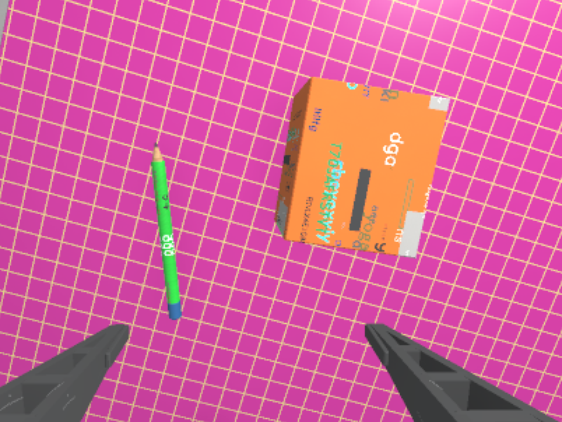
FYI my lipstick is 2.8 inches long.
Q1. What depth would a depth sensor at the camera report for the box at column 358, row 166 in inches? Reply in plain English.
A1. Its depth is about 8.5 inches.

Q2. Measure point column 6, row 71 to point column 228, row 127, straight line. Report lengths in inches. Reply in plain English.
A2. Approximately 7 inches.

